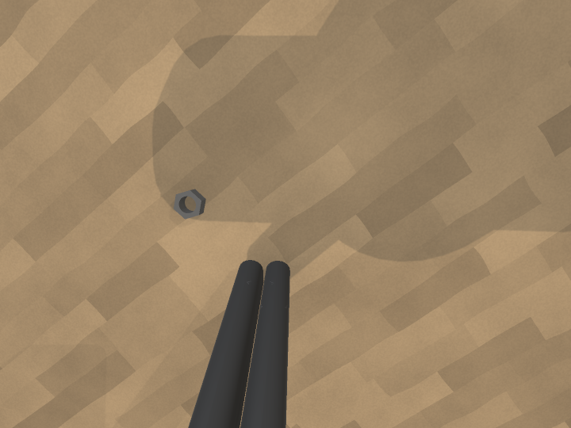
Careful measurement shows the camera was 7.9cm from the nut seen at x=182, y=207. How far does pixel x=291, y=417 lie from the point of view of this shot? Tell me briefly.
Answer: The camera is 9.4cm from pixel x=291, y=417.
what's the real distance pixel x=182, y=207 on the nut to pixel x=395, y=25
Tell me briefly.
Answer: I get 7.9cm.
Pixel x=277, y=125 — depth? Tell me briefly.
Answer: 7.6cm.
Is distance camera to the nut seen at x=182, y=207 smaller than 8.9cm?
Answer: yes
